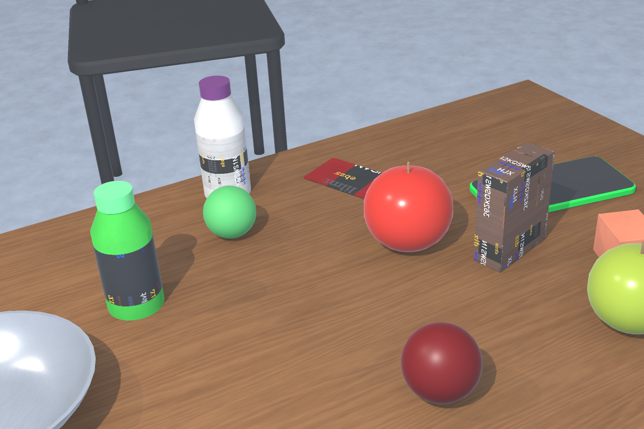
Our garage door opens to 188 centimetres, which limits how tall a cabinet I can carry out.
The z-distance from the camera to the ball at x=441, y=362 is 58 centimetres.
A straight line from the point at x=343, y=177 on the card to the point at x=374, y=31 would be 225 centimetres long.
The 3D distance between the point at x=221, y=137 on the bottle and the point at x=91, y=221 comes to 16 centimetres.
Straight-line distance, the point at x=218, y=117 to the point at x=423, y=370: 36 centimetres.
